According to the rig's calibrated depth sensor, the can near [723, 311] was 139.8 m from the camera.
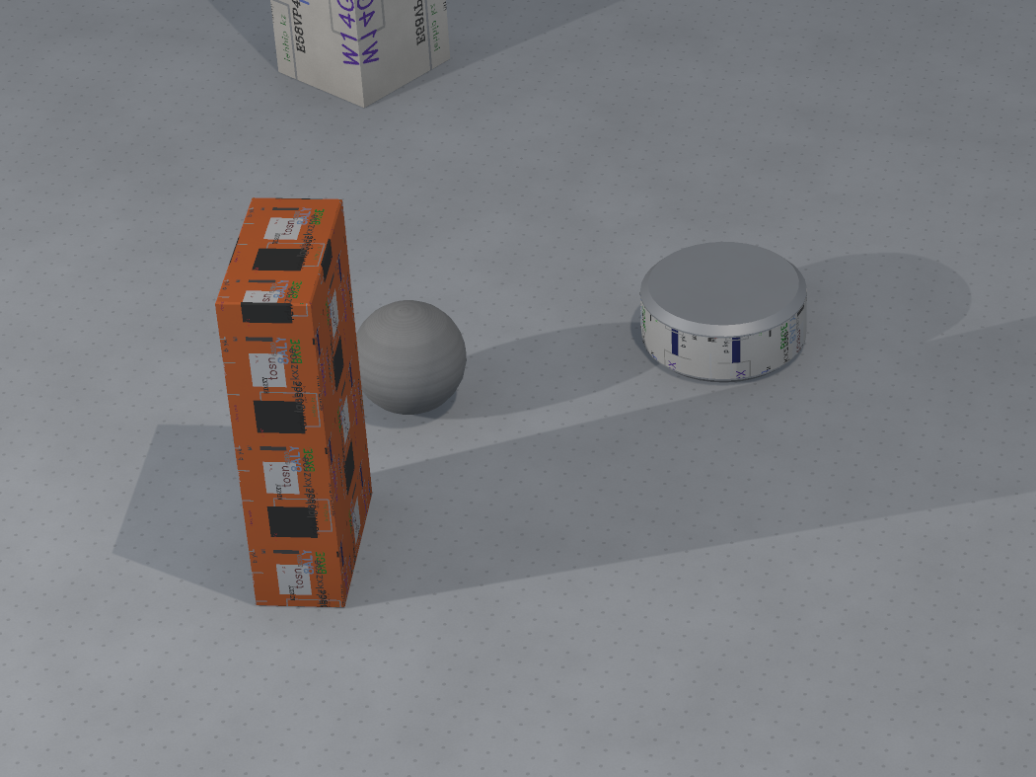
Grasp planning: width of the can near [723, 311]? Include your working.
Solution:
139.8 m can't be right, so I'll go by the picture.
Depth ≈ 139.8 cm
Edges: (640, 311), (806, 311)
Size in the image = 806 − 640 = 166 px
Focal length ≈ 2770 px
Physical size = depth × size in the image ÷ focal length = 139.8 × 166 ÷ 2770 = 8.4 cm
